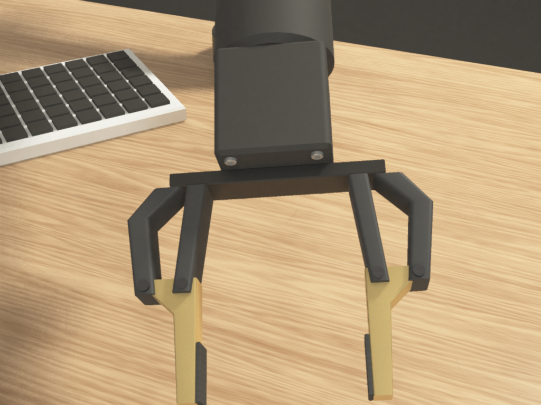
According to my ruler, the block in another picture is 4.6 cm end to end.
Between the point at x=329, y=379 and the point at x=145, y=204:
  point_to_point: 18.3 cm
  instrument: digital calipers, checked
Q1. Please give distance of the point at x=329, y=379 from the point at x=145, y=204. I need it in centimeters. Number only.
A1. 18.3

